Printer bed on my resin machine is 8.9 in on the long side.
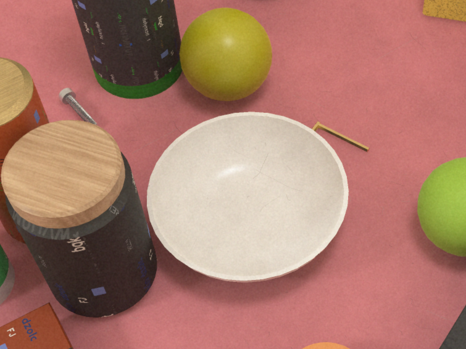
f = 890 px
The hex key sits 25.3 in from the camera.
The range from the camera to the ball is 24.1 in.
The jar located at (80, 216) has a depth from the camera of 18.5 in.
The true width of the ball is 2.5 in.
